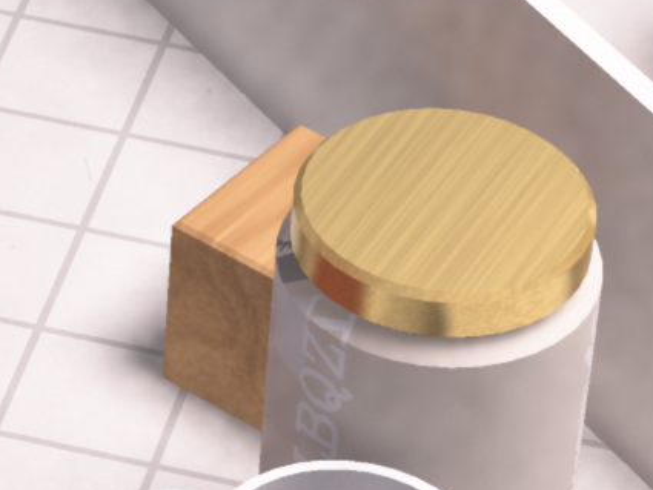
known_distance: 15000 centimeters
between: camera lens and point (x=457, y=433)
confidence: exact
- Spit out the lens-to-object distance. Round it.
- It looks closer to 127 centimeters, so I'd double-check that 15000 centimeters.
